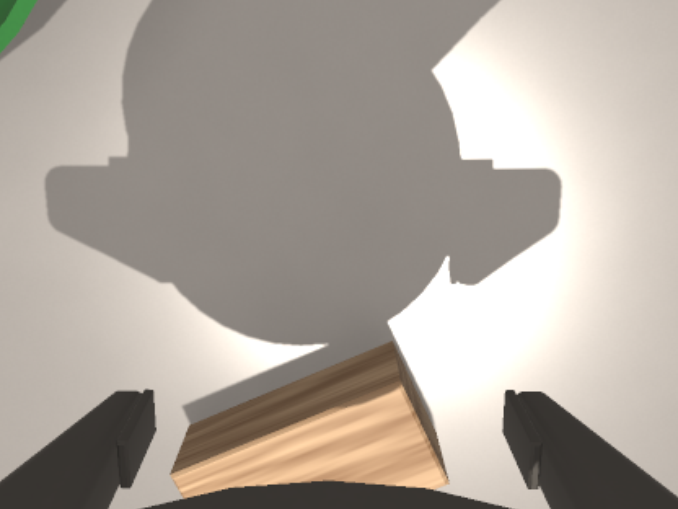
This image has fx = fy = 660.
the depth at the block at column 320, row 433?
16.4 centimeters

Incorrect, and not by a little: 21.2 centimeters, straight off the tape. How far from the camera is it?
21.2 centimeters

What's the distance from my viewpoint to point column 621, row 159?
21.6 centimeters

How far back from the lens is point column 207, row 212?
22.1 centimeters

